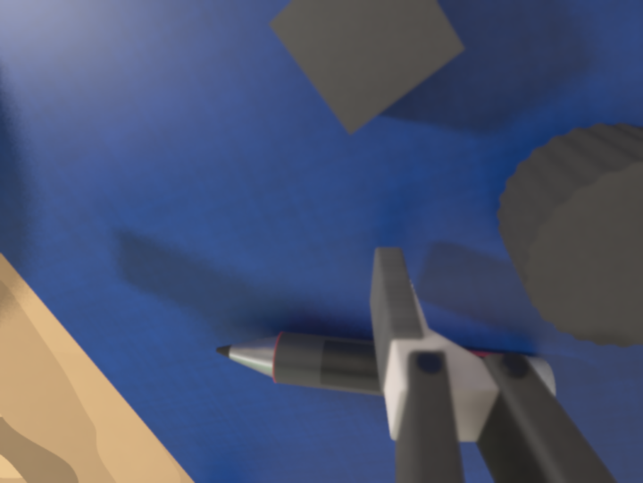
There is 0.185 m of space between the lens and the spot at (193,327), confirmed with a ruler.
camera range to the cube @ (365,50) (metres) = 0.09
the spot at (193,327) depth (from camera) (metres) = 0.185
